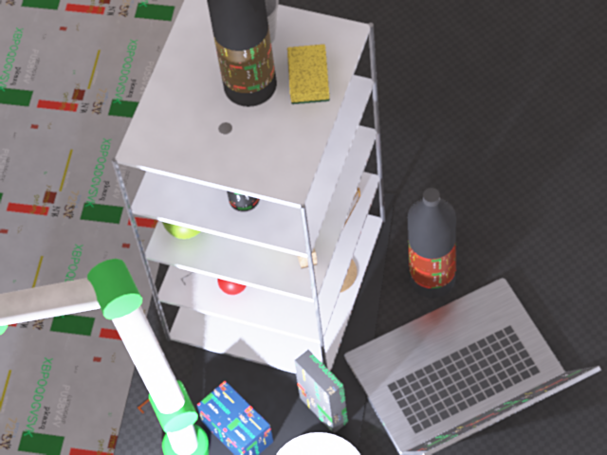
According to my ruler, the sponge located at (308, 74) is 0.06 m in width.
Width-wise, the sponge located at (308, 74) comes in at 0.06 m.
